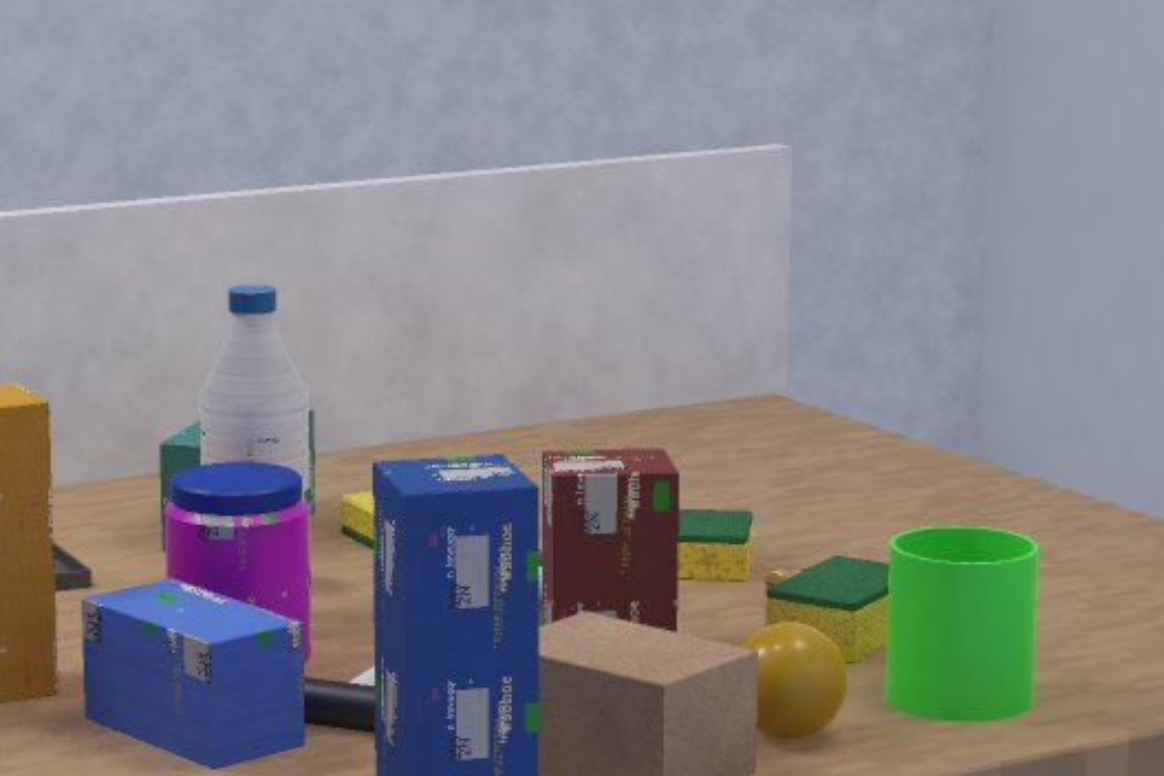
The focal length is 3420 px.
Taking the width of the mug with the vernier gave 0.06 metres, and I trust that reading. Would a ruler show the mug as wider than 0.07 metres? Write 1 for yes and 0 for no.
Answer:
0
